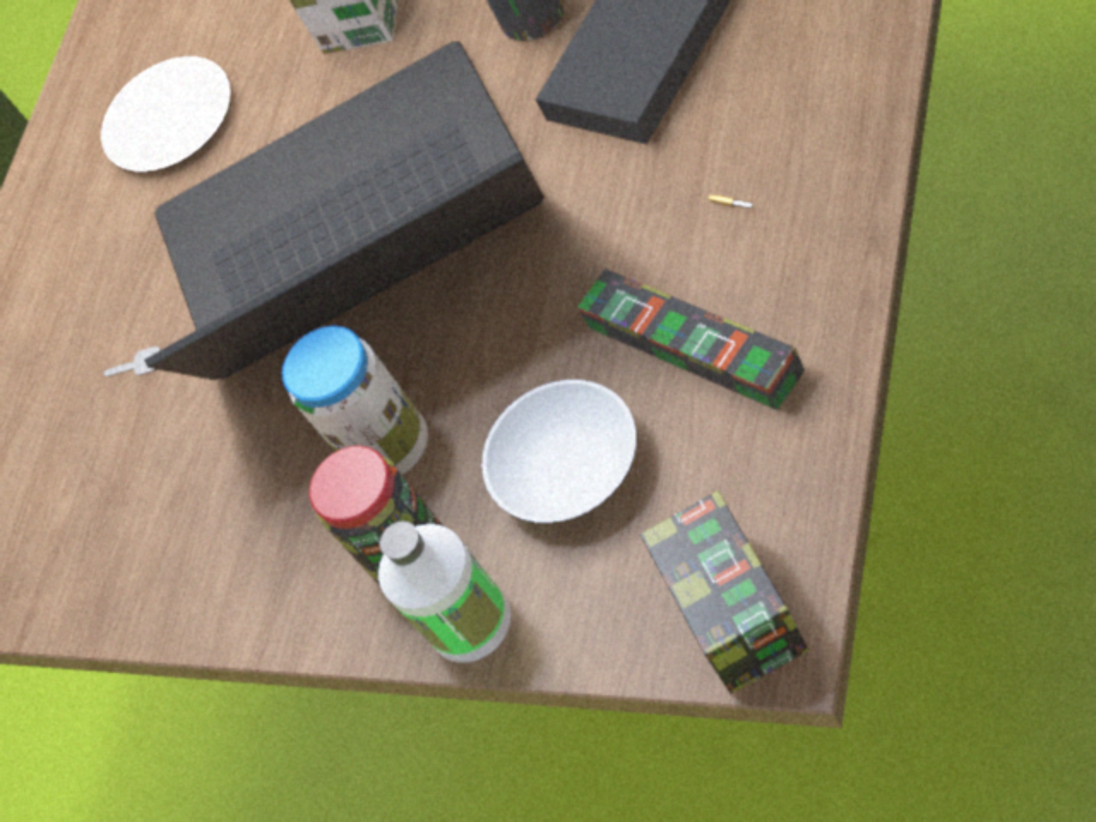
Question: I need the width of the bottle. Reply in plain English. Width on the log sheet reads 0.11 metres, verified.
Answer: In reality, the bottle is 0.11 metres wide.

